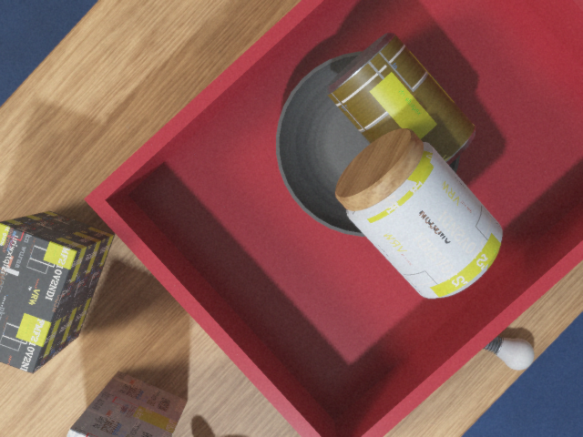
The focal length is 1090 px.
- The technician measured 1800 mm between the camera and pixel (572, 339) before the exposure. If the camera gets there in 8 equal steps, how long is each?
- That would be 225 mm.
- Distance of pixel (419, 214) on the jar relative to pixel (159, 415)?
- It comes to 288 mm.
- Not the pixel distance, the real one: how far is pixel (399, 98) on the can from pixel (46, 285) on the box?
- It comes to 315 mm.
